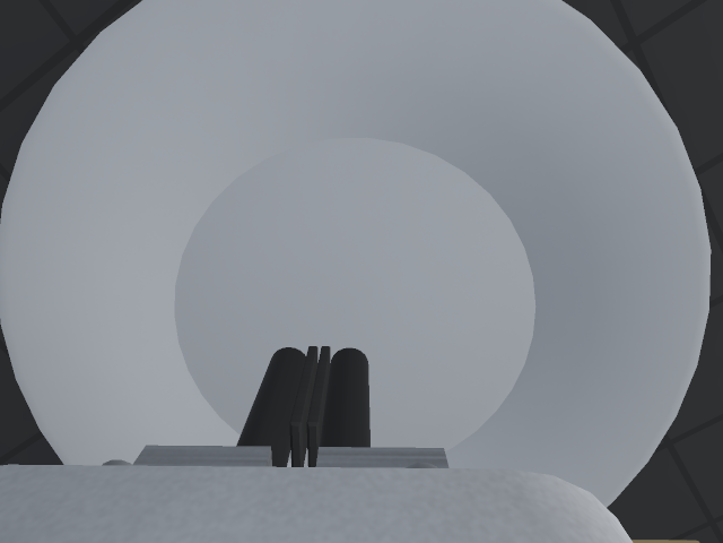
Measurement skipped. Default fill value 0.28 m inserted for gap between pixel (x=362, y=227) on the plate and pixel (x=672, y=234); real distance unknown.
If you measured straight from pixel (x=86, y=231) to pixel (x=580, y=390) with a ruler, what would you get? 0.161 m
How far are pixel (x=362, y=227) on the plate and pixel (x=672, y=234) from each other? 0.088 m
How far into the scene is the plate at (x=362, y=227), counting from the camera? 0.137 m
